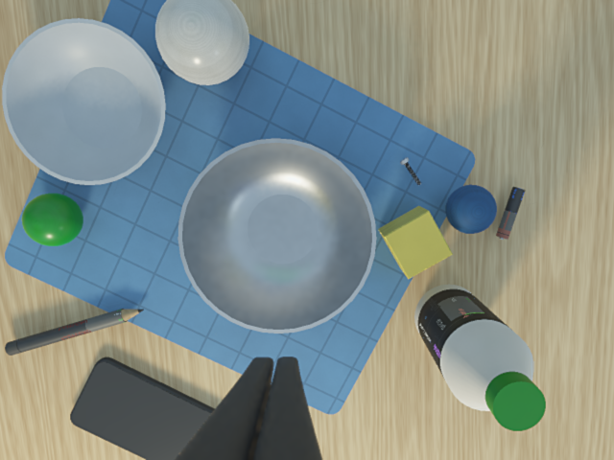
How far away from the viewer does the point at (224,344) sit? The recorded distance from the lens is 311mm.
You said it's 311mm.
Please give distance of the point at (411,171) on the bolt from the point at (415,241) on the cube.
47mm
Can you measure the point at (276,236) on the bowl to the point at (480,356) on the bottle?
138mm
